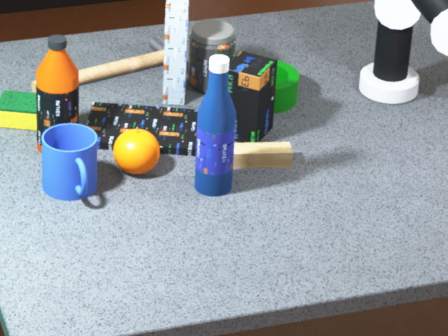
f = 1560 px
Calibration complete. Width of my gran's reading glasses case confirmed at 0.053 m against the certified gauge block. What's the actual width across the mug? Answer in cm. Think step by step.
Distance from the camera ~ 243.5 cm
Endpoints: (42, 162), (96, 162)
Apparent span = 96 - 42 = 54 px
Physical span = distance from the camera * apparent span / focal length = 243.5 * 54 / 1560 = 8.4 cm
